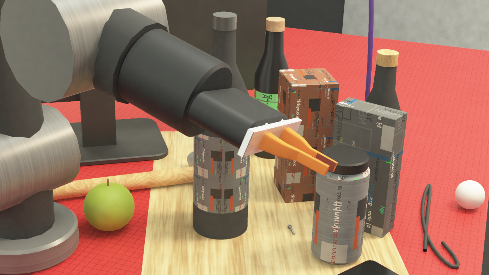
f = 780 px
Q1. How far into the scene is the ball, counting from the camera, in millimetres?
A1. 1132

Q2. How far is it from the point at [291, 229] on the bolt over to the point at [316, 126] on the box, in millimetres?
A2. 153

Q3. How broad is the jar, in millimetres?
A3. 65

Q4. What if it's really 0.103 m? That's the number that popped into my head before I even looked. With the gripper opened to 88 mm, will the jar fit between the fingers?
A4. yes

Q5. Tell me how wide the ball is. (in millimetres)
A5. 42

